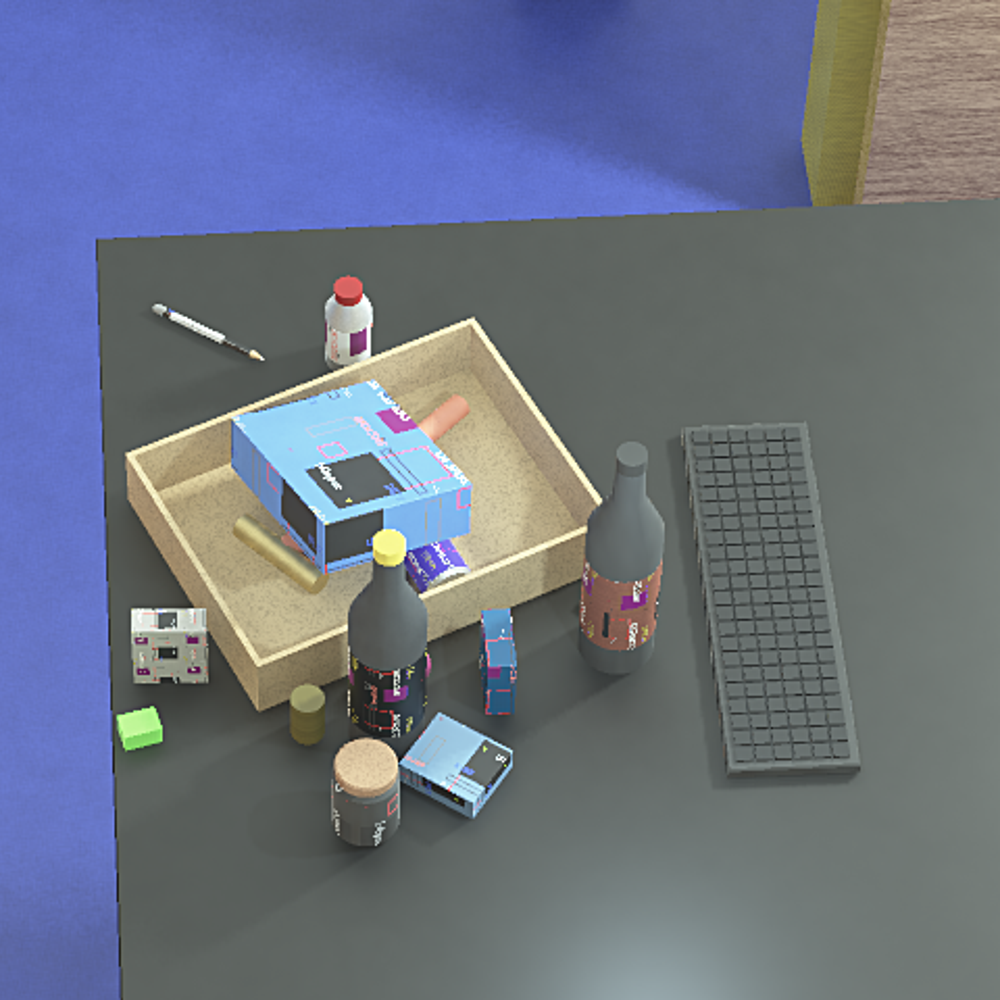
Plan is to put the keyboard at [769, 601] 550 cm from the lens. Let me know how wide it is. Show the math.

Depth ≈ 418.2 cm
Endpoints: (704, 608), (832, 591)
Apparent size = sqrt((832 - 704)^2 + (608 - 591)^2) = 129 px
Focal length ≈ 4170 px
True size = depth * apparent size / focal length = 418.2 * 129 / 4170 = 12.9 cm
